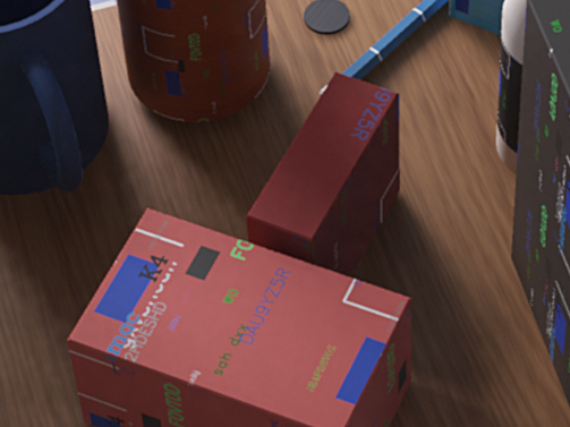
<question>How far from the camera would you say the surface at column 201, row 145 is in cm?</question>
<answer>Approximately 101.3 centimeters.</answer>
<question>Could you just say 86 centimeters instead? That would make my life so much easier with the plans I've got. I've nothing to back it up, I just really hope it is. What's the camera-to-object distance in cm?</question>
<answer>It's about 101.3 centimeters away.</answer>
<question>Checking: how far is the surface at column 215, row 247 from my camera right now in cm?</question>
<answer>Approximately 90.5 centimeters.</answer>
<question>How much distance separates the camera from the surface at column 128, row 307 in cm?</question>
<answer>Estimated at 89 centimeters.</answer>
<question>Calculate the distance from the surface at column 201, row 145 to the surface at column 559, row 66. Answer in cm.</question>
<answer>My estimate is 24 centimeters.</answer>
